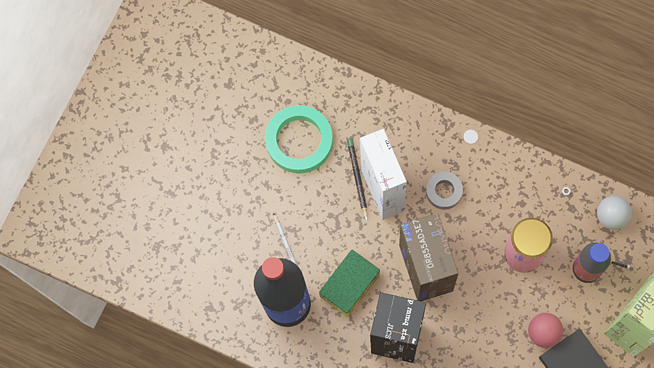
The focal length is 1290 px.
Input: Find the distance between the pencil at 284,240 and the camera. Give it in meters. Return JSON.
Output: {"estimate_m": 2.13}
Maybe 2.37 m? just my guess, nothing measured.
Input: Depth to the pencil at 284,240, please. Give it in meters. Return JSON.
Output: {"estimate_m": 2.13}
